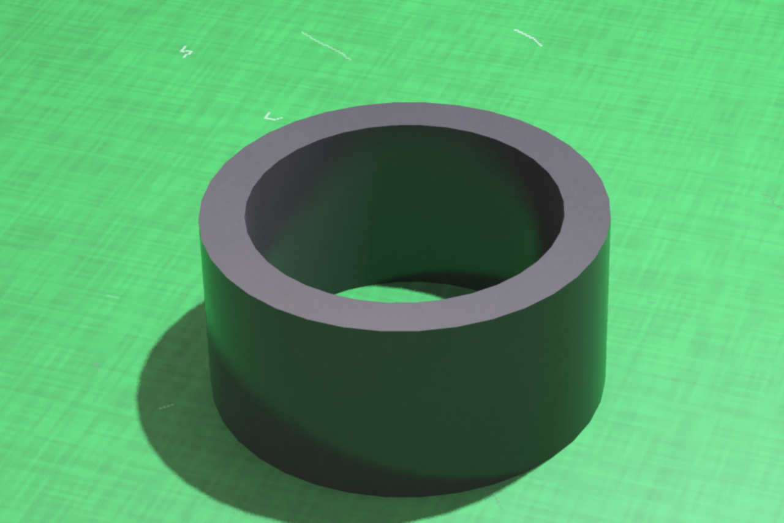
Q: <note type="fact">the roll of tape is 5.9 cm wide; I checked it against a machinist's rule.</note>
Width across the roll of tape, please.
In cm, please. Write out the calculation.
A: Real size ≈ 5.9 cm (given)
There's nothing to calculate: the width is 5.9 cm.
